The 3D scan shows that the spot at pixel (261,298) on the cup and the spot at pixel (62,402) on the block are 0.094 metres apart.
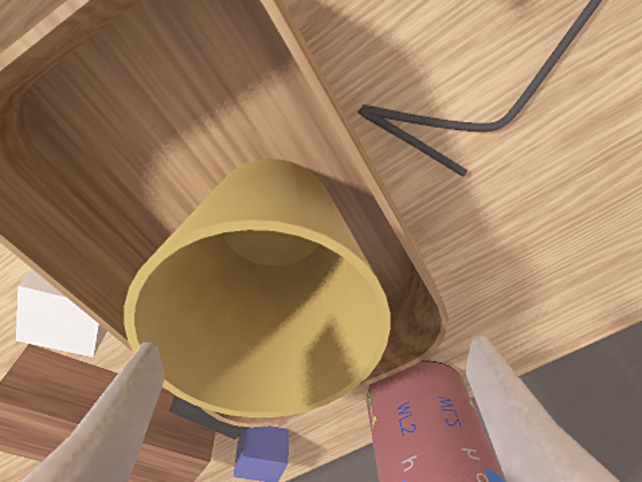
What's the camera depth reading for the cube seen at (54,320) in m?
0.138 metres

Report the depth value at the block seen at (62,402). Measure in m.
0.164 metres

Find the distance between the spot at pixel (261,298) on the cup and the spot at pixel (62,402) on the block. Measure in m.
0.094 metres

